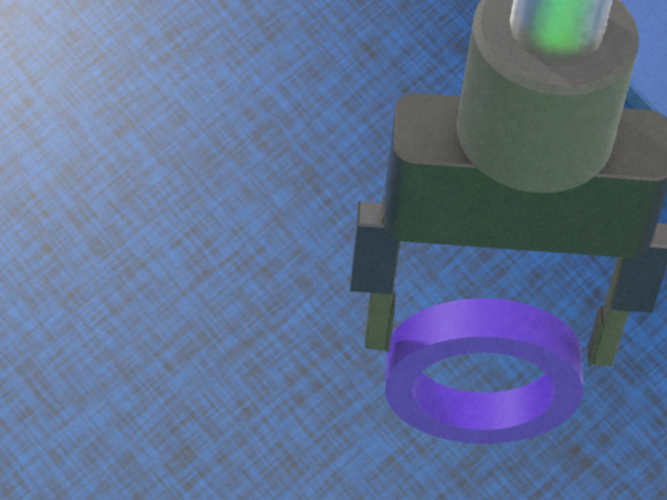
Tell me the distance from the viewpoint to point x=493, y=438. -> approx. 113.7cm
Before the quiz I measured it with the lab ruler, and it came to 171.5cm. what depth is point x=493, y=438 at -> 171.5cm
